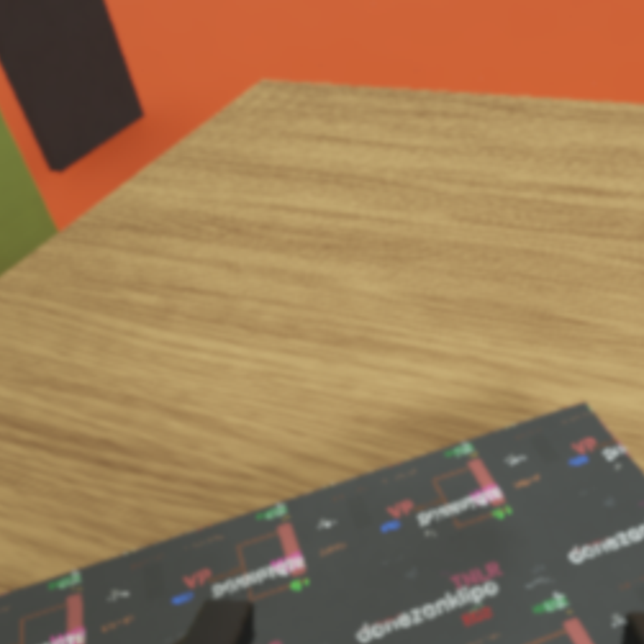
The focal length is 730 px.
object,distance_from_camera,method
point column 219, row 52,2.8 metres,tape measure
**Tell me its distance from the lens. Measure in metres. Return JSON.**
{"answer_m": 2.8}

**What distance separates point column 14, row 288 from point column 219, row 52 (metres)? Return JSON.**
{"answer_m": 2.617}

